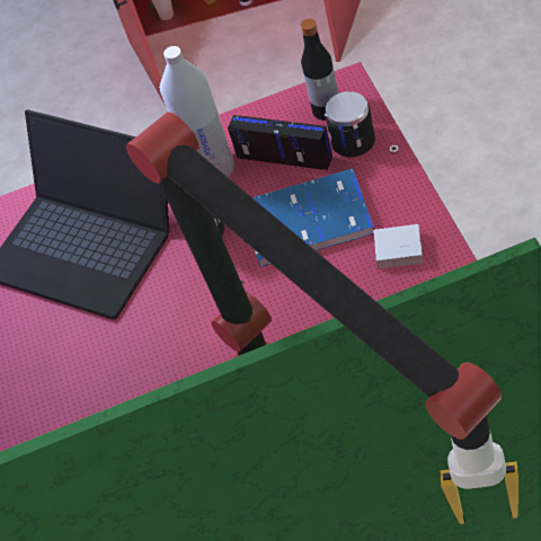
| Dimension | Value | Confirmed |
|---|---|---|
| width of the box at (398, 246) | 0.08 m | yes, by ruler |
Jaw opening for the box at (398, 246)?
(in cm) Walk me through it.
Physical size ≈ 8.0 cm (your figure)
No estimate is needed, so the answer is 8.0 cm.
